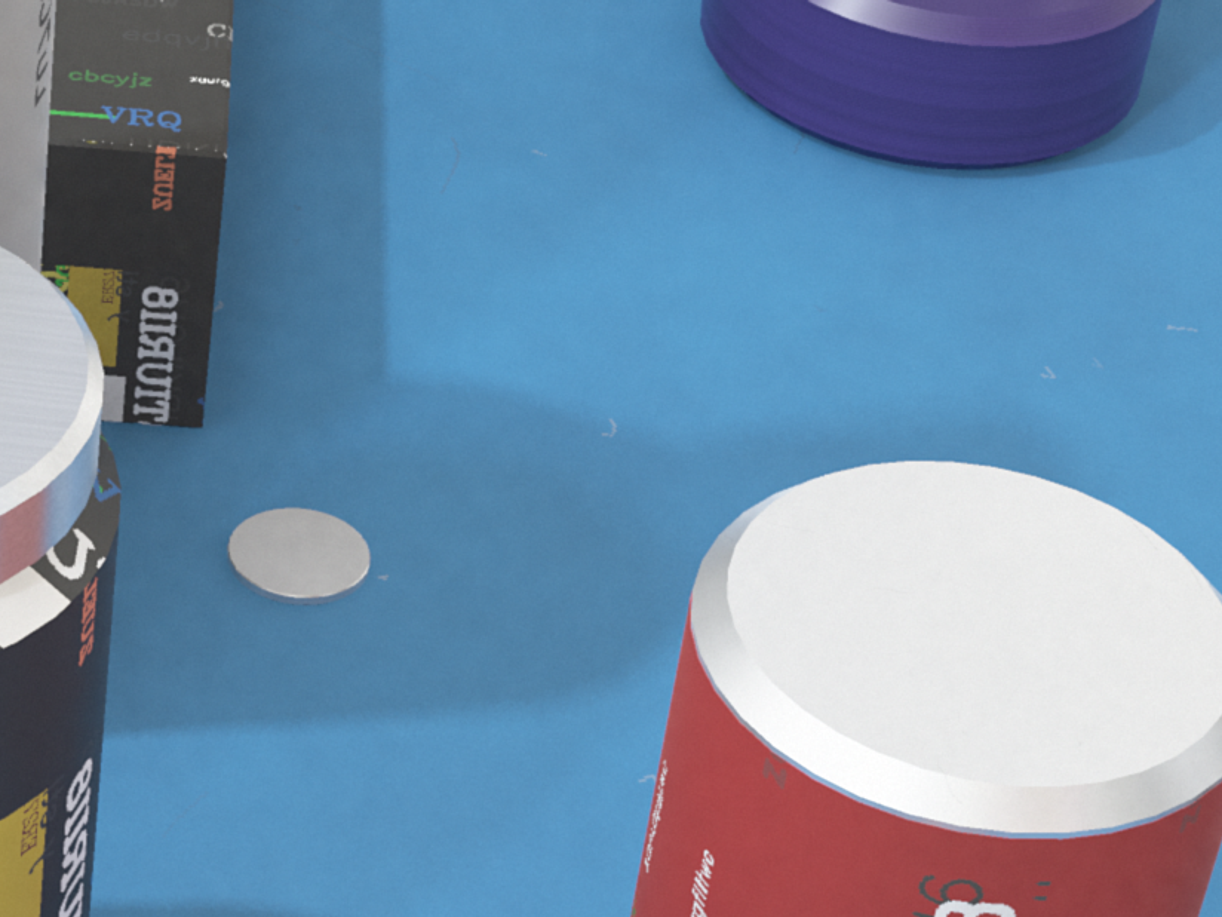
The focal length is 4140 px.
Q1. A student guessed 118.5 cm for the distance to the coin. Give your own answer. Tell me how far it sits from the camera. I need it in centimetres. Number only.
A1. 70.5

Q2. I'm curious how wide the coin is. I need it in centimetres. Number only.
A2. 2.4

